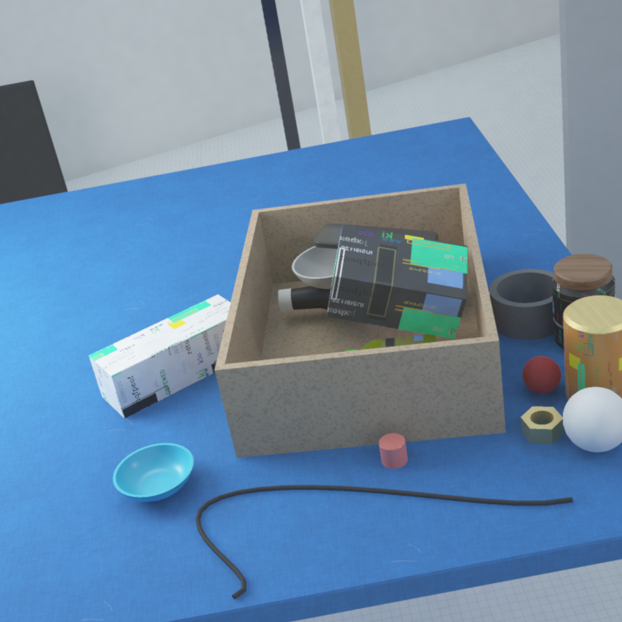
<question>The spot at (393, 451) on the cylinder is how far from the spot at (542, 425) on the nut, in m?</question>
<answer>The distance is about 0.16 m.</answer>
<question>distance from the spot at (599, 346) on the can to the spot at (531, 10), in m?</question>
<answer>The distance is about 4.342 m.</answer>
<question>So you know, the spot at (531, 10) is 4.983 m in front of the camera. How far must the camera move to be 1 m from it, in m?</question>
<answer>Going by the figure you gave, it's 3.983 m.</answer>
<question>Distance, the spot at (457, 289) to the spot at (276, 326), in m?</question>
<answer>Straight line: 0.299 m.</answer>
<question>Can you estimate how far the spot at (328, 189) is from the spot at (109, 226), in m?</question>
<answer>Straight line: 0.389 m.</answer>
